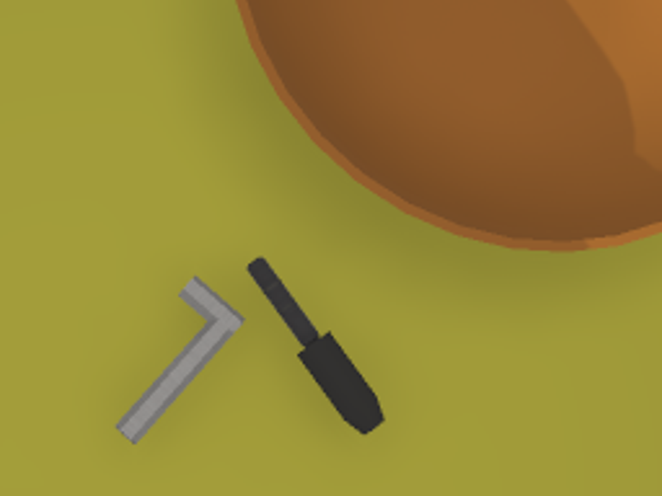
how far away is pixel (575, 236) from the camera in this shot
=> 33.2 centimetres
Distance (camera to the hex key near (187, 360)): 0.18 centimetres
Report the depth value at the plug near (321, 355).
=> 34 centimetres
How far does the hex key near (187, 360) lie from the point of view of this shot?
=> It looks closer to 33.8 centimetres, so I'd double-check that 0.18 centimetres.
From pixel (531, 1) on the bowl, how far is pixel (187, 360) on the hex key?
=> 16.1 centimetres
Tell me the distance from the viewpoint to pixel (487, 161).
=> 36.5 centimetres
